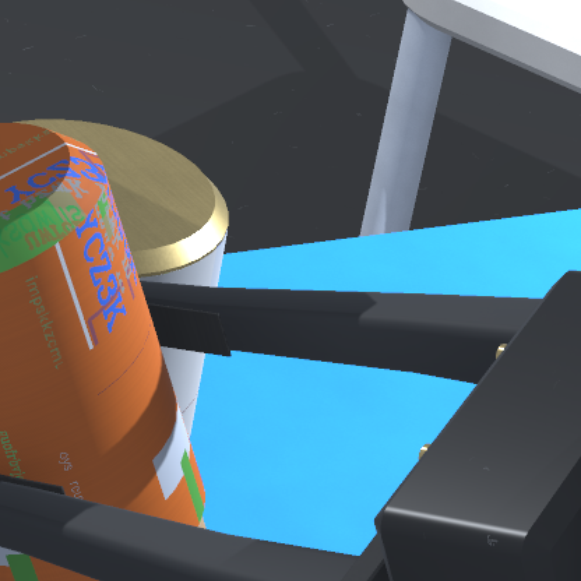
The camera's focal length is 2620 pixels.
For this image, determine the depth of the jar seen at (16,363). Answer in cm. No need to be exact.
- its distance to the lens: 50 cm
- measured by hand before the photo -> The stated value is 50 cm.
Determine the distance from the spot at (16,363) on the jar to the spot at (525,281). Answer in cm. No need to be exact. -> 31 cm
